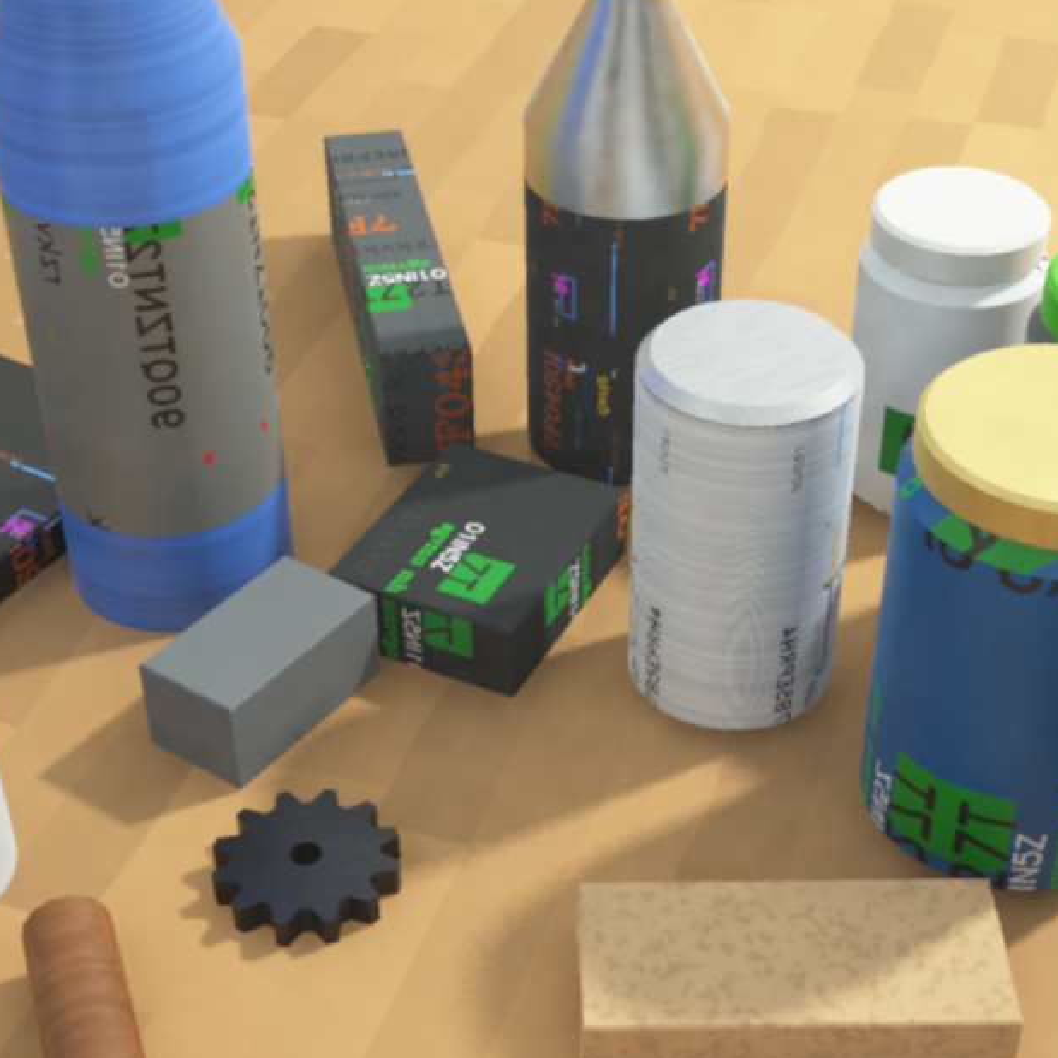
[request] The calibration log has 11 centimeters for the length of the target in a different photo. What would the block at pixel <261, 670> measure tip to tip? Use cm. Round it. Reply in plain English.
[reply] The span of the block at pixel <261, 670> along its longest direction is 8 centimeters.
